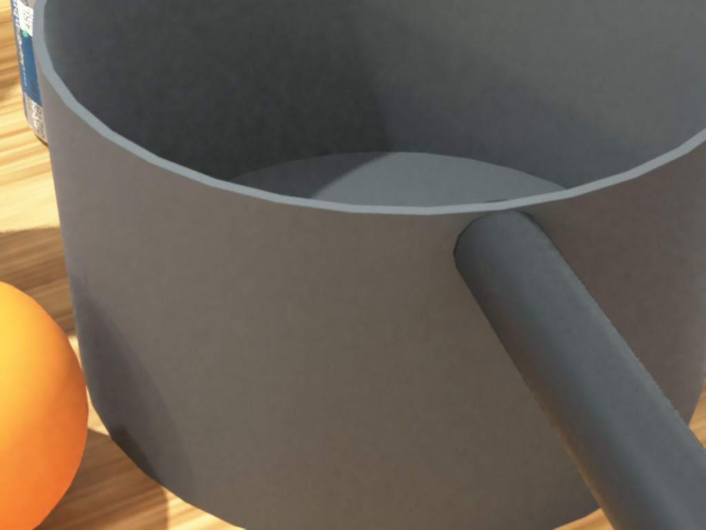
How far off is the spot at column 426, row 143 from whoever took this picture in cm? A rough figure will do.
62 centimetres
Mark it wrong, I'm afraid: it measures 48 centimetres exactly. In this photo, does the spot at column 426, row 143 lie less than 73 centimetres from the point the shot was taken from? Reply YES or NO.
YES
